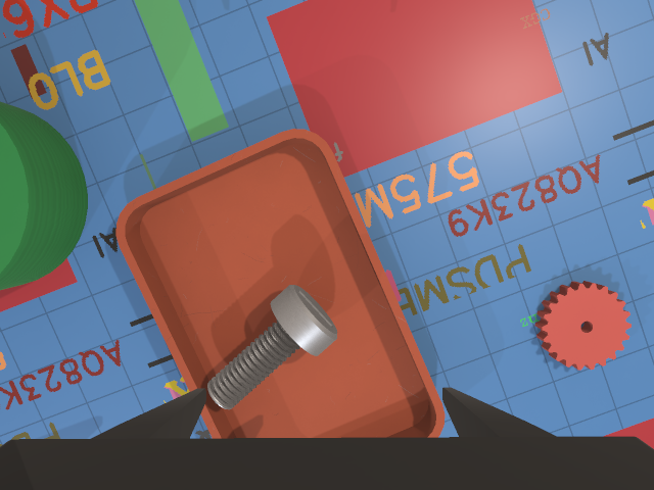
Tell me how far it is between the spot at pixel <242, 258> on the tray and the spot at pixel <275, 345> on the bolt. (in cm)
Approximately 5.4 centimeters
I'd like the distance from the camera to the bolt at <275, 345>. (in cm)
Approximately 21.8 centimeters
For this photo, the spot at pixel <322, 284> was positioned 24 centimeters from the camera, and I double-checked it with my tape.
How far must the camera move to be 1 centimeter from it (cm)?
23 centimeters
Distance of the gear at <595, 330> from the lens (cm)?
Approximately 23.6 centimeters
